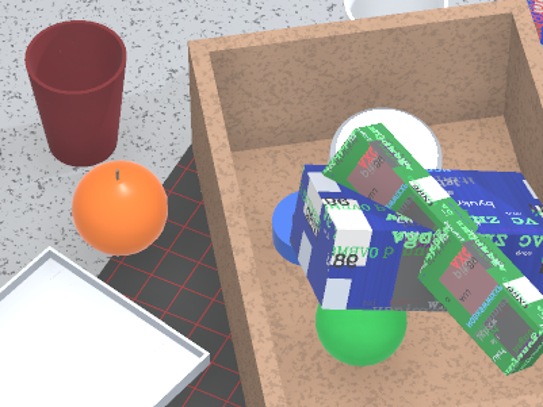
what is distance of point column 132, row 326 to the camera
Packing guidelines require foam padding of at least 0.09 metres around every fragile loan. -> Relative to the camera, point column 132, row 326 sits at a depth of 2.11 metres.
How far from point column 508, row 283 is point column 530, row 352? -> Measured point to point, point column 530, row 352 and point column 508, row 283 are 0.05 metres apart.
